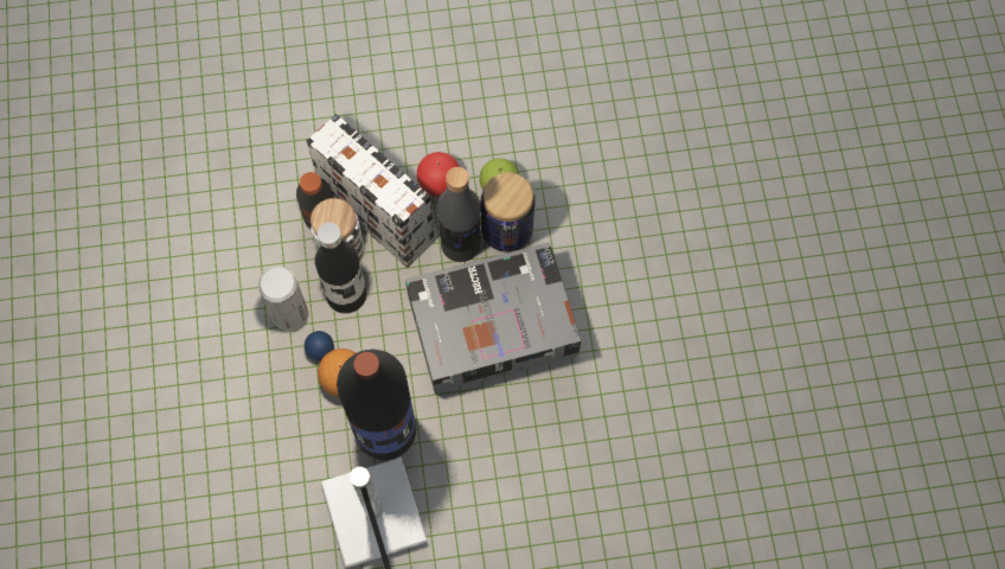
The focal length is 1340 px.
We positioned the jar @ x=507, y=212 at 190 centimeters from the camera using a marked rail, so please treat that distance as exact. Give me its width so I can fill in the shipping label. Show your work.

Depth = 190.0 cm (as stated)
Edge pixels: (481, 212), (533, 212)
Span in pixels = 533 − 481 = 52 px
Physical span = depth × span in pixels ÷ focal length = 190.0 × 52 ÷ 1340 = 7.4 cm
